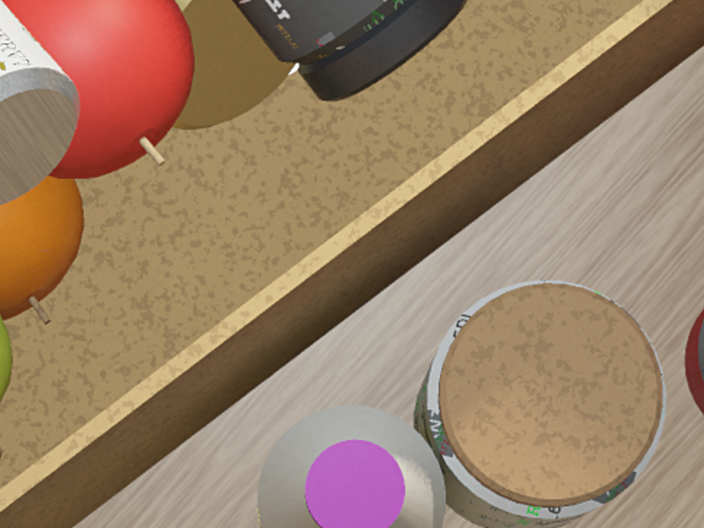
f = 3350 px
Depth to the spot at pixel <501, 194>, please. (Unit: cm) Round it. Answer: 116 centimeters, roughly.
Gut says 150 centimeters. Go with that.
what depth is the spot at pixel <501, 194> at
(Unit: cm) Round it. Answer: The camera is 116 centimeters from the spot at pixel <501, 194>.
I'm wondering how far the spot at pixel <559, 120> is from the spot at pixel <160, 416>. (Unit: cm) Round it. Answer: About 16 centimeters, straight-line.
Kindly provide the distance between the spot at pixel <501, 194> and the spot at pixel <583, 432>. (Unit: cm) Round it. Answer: About 15 centimeters, straight-line.
